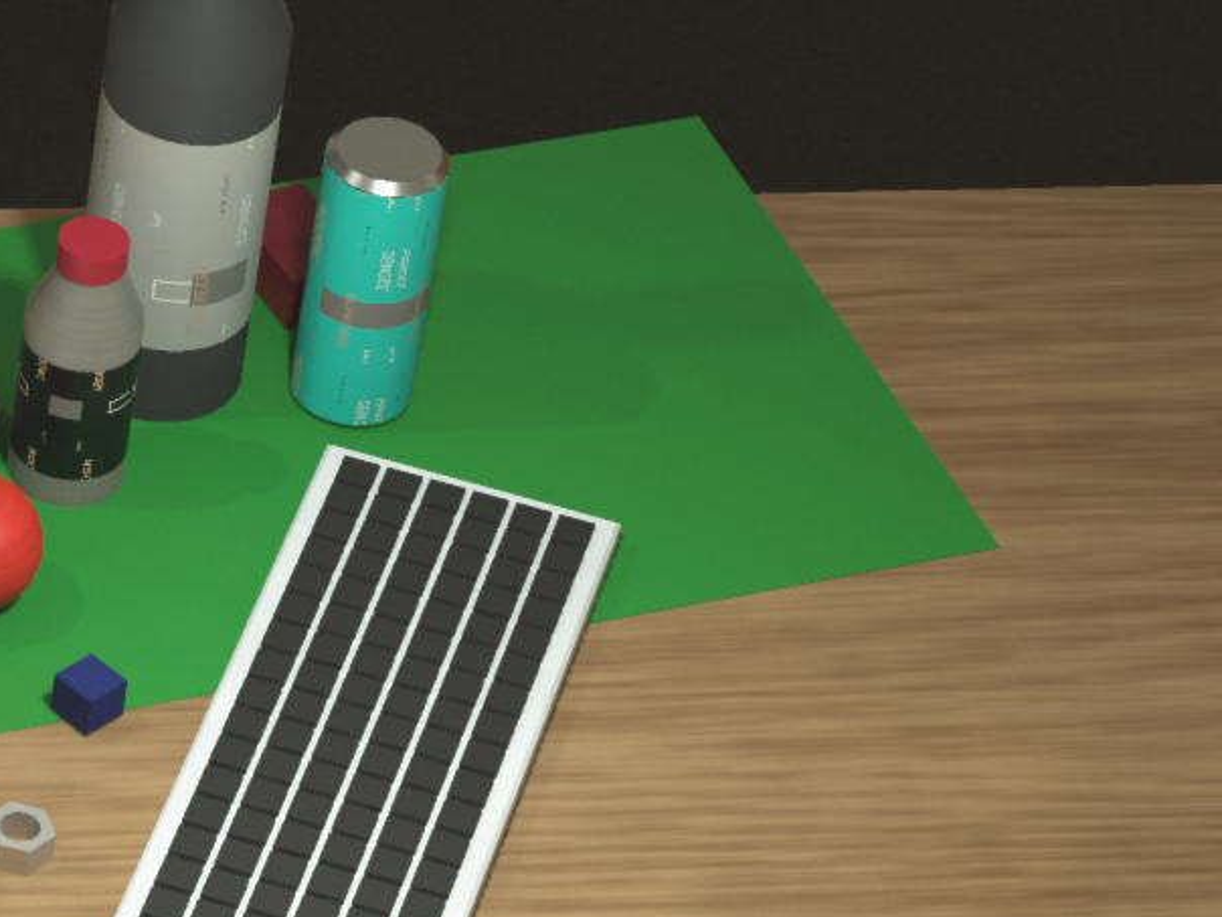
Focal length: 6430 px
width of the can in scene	0.05 m
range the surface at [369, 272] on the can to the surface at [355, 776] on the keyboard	0.25 m
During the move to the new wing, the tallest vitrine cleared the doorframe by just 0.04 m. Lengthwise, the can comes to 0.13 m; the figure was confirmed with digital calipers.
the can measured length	0.13 m
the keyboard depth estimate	2.41 m
